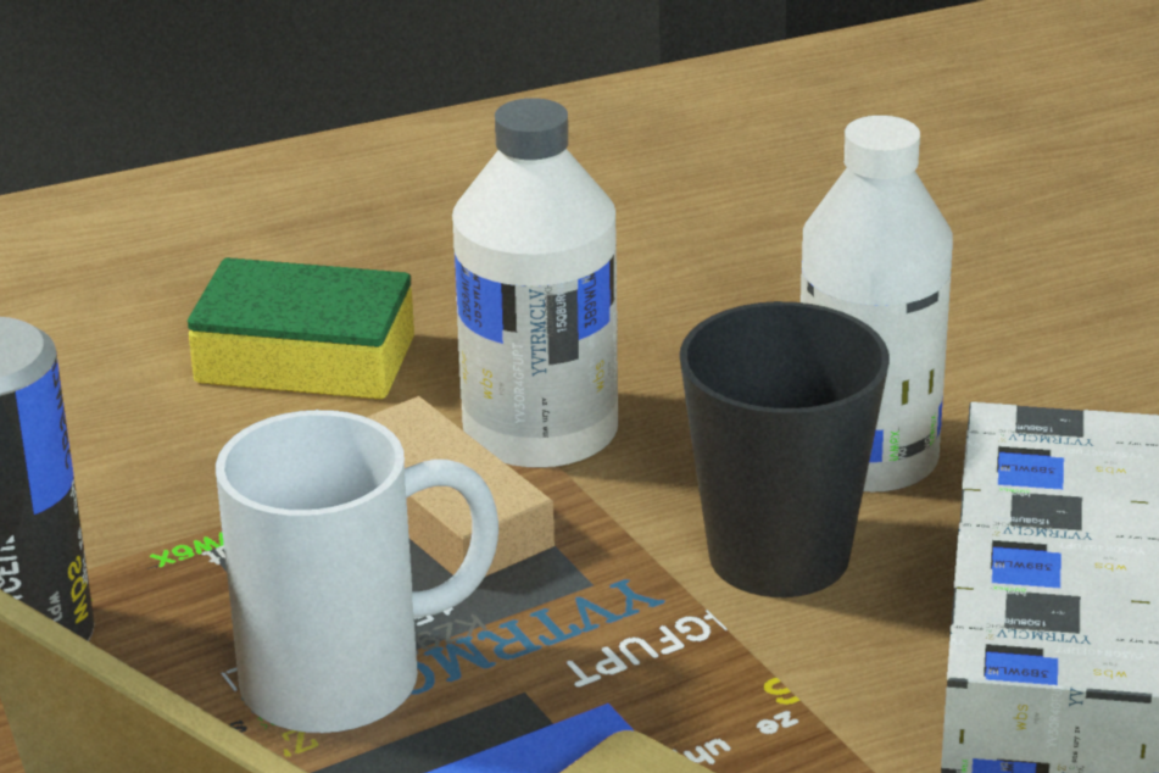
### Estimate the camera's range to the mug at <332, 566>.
102.6 cm.

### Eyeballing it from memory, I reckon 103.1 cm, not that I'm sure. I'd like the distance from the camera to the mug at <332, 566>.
102.6 cm.

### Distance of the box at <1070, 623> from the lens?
102.1 cm.

